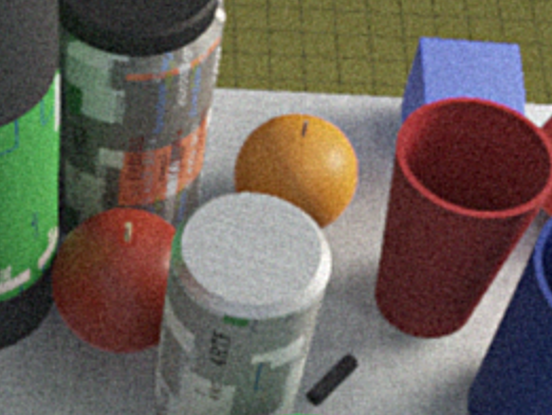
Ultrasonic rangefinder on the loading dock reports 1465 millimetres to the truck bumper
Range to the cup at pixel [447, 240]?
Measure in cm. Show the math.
Actual size: about 6.4 cm
Opposite edges: (391, 178), (509, 252)
Size in the image = sqrt((509 - 391)^2 + (252 - 178)^2) = 139 px
Focal length: about 1400 px
Distance = focal length * actual size / size in the image = 1400 * 6.4 / 139 = 64.5 cm
